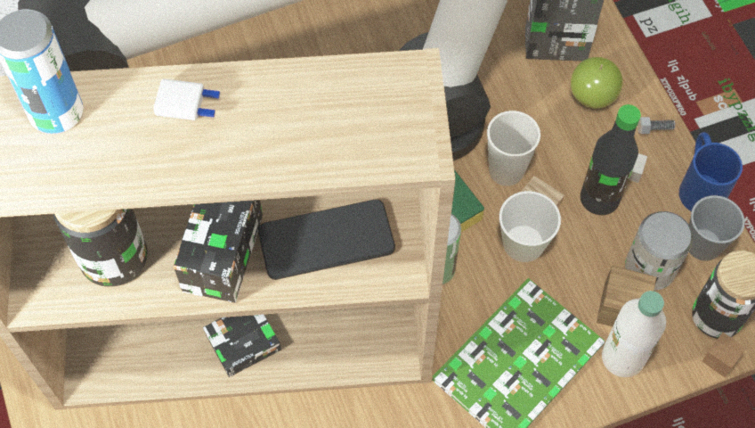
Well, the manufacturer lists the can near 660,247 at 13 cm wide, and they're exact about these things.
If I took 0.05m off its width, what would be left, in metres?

0.08m

